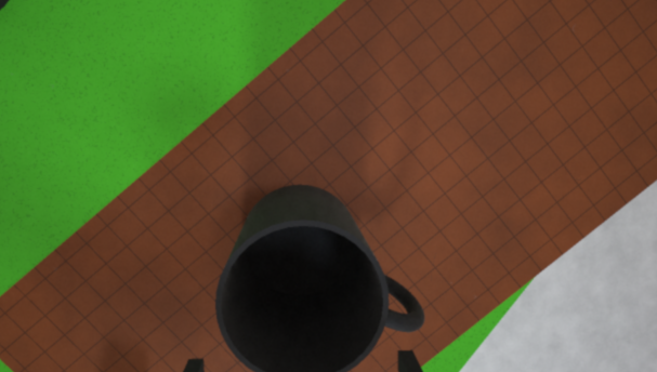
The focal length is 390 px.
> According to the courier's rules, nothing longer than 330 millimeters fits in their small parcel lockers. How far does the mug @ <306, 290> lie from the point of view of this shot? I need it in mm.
about 305 millimeters
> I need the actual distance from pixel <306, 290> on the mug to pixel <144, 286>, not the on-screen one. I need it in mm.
about 123 millimeters
